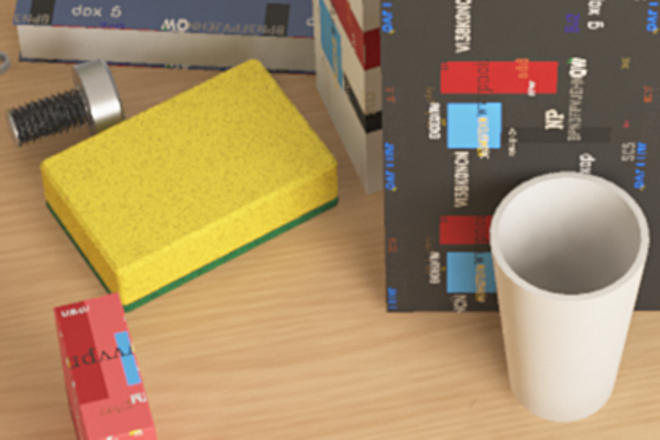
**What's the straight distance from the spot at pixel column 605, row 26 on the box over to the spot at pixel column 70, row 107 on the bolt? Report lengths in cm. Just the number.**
31

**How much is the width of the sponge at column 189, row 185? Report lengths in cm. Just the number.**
8

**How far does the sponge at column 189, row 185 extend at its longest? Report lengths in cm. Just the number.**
12

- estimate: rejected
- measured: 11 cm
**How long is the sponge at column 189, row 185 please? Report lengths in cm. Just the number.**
11

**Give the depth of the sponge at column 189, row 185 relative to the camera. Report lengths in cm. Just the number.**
137

